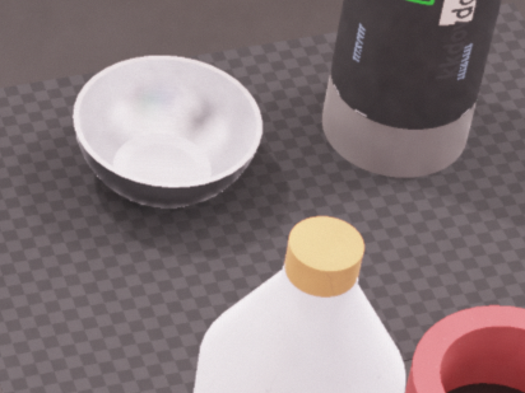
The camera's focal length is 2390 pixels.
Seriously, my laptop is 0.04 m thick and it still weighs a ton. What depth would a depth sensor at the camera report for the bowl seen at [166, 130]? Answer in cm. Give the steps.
Real size ~ 10.8 cm
Edge pixels: (75, 132), (260, 132)
Size in pixels = 260 - 75 = 185 px
Distance = focal length * real size / size in pixels = 2390 * 10.8 / 185 = 139.5 cm
